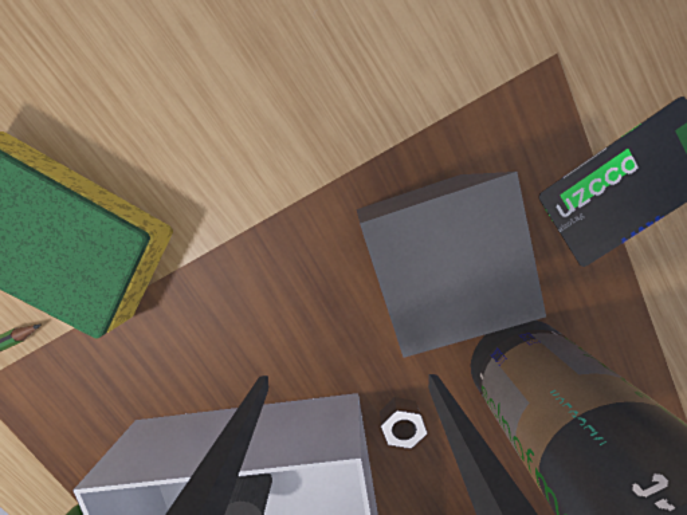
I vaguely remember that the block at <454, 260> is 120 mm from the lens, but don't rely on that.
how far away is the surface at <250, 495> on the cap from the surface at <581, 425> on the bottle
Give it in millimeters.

193 mm

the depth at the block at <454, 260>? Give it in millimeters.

126 mm

